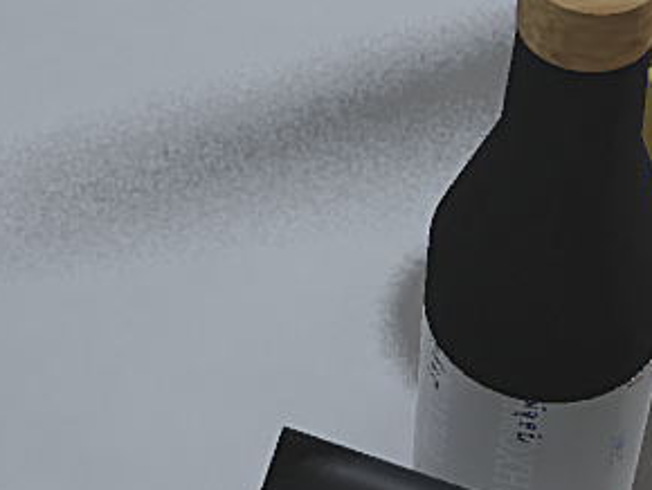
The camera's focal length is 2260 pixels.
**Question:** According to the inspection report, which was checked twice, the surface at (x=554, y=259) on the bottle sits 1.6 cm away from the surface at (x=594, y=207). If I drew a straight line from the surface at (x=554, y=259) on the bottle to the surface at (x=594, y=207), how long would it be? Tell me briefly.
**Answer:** Based on your figure, 1.6 cm.

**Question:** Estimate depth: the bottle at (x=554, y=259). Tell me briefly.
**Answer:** It's 51.6 cm away.

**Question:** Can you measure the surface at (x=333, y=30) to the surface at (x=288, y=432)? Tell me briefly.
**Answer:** 28.3 cm

